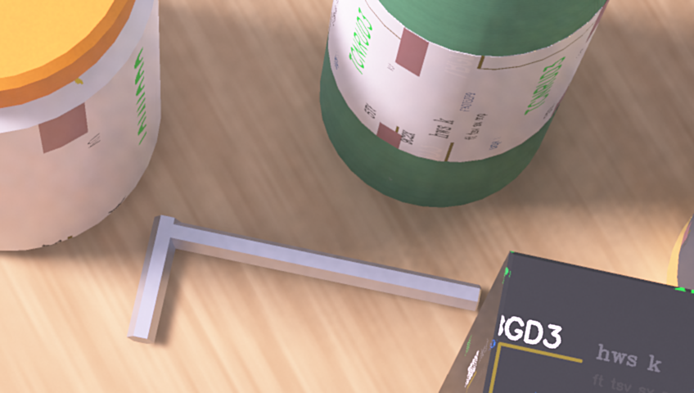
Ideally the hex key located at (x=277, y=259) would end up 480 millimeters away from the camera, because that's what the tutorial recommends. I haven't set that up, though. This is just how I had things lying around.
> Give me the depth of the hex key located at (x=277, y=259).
605 millimeters.
